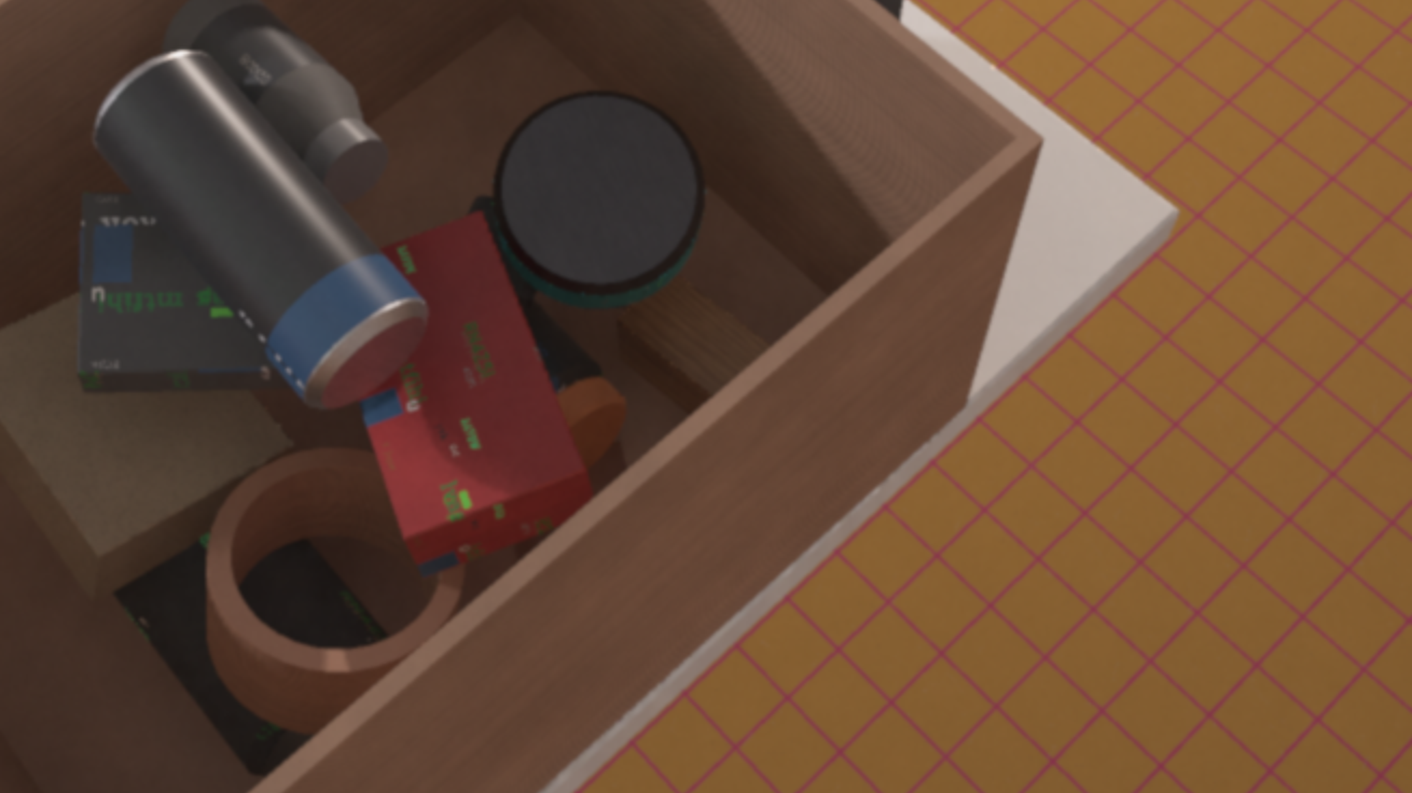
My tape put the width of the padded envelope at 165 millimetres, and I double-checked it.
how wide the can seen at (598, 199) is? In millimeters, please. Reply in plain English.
Maybe 83 millimetres.
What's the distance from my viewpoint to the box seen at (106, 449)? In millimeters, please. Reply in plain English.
About 684 millimetres.
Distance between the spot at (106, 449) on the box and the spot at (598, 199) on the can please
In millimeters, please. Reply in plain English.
Approximately 211 millimetres.
